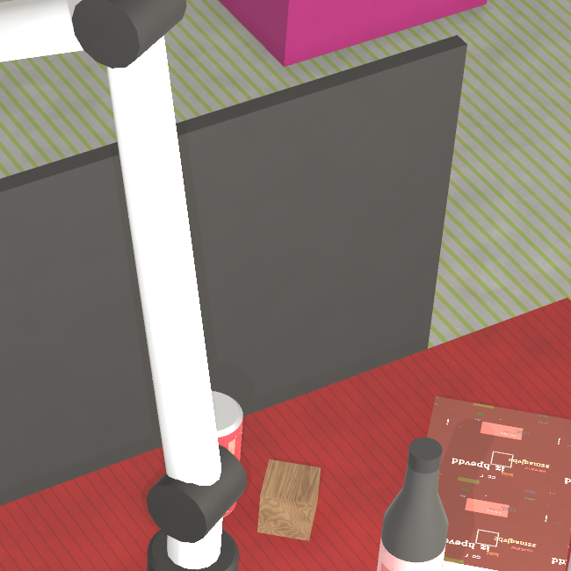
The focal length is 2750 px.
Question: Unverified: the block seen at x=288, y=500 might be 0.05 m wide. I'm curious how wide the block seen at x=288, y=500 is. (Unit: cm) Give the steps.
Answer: Depth: about 267.4 cm
Edge pixels: (260, 495), (316, 504)
Size in the image = sqrt((316 - 260)^2 + (504 - 495)^2) = 57 px
Actual size = depth * size in the image / focal length = 267.4 * 57 / 2750 = 5.5 cm
